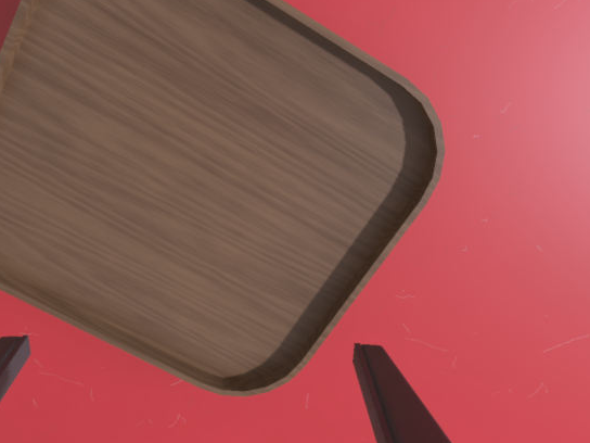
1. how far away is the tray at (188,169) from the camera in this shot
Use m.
0.219
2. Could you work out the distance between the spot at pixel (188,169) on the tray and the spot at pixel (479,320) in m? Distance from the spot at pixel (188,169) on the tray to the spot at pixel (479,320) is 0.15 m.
0.15
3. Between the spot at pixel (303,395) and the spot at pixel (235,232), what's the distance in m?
0.093
